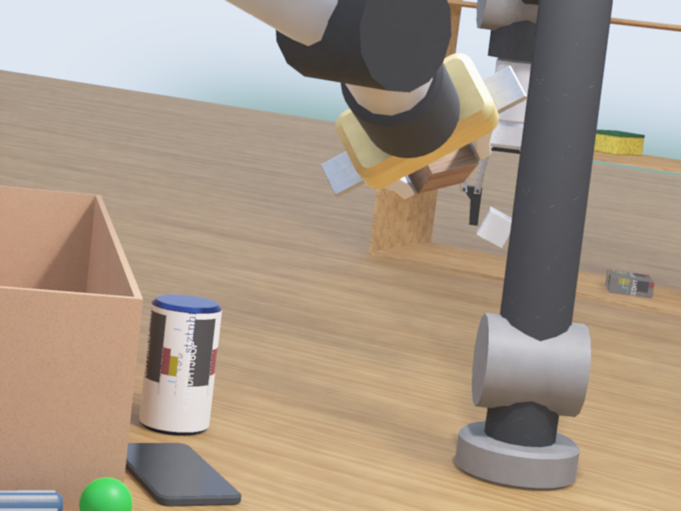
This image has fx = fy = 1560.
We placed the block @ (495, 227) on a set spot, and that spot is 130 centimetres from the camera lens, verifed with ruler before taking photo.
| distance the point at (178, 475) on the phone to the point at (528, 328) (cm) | 26.1 |
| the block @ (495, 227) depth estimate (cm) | 130 |
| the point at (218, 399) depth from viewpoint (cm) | 120.6 |
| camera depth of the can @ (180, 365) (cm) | 107.9 |
